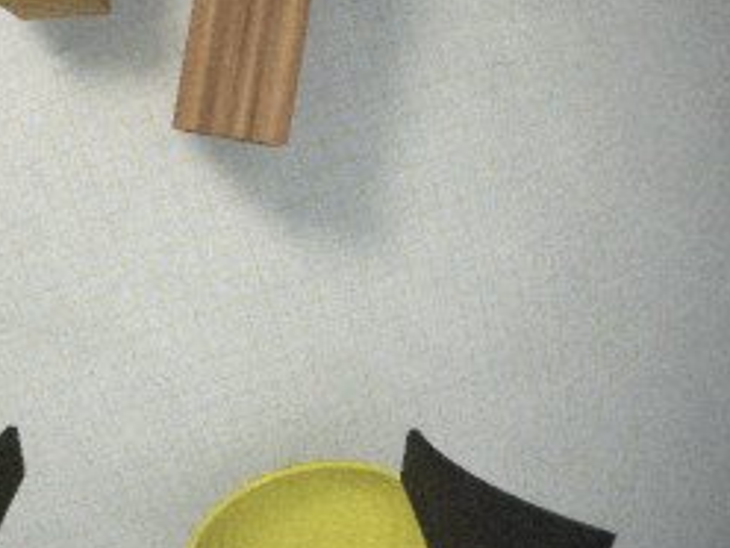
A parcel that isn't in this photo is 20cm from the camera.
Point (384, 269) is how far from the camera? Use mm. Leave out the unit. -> 245
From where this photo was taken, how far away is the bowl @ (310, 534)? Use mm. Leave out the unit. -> 264
